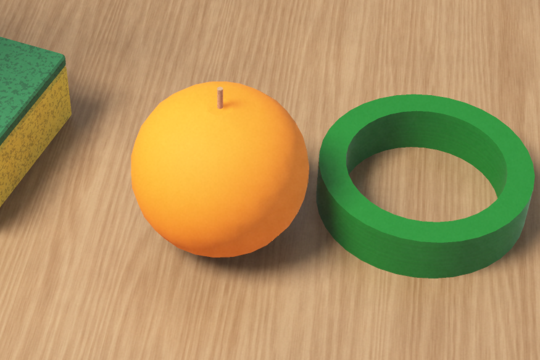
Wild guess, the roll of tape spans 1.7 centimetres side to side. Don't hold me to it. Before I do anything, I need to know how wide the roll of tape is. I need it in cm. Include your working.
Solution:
Distance ~ 57.5 cm
Edge pixels: (317, 178), (531, 194)
Span in the image = sqrt((531 - 317)**2 + (194 - 178)**2) = 215 px
Focal length ~ 1240 px
True span = distance * span in the image / focal length = 57.5 * 215 / 1240 = 10.0 cm
